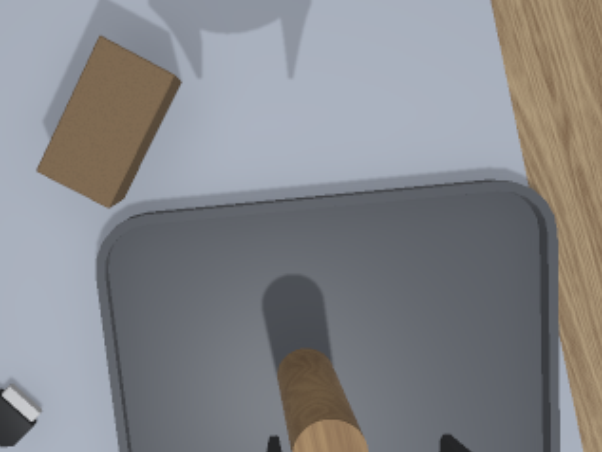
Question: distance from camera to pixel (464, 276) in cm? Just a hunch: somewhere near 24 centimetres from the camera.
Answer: ~35 centimetres

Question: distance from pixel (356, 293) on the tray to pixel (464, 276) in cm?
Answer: ~6 centimetres

